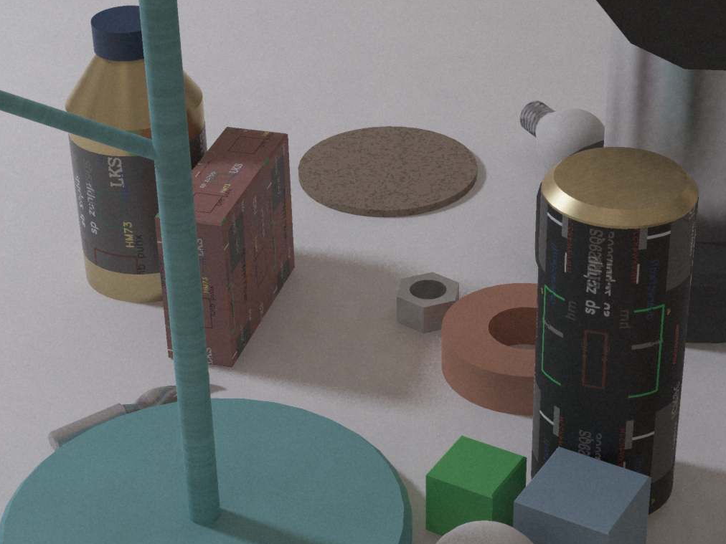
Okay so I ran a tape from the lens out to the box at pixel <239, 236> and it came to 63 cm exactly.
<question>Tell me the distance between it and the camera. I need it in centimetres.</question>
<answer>63 cm.</answer>
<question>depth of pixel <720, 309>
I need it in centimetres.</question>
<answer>Approx. 63.8 cm.</answer>
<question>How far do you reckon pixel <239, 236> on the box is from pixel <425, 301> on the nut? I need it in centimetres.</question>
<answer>Approx. 7.9 cm.</answer>
